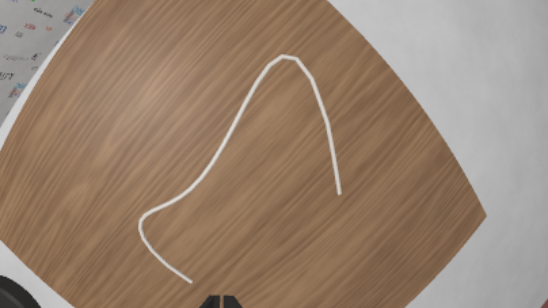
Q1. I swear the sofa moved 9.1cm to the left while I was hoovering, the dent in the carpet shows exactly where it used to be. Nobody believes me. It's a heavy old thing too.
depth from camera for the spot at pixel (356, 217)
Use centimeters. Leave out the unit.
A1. 21.2

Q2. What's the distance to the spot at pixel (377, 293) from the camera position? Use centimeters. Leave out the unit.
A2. 23

